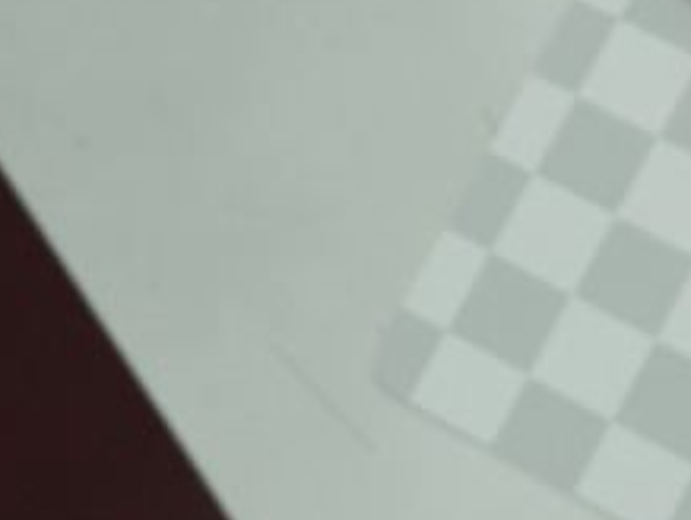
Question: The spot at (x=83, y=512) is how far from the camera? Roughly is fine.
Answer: about 1.07 meters

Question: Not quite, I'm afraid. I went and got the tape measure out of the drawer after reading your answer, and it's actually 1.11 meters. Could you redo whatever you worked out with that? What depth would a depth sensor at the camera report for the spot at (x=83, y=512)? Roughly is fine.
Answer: 1.11 meters

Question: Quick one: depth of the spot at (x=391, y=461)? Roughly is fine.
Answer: about 0.36 meters

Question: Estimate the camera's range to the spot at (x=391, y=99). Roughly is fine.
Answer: about 0.38 meters

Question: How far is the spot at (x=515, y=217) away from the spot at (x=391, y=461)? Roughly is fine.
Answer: about 0.1 meters

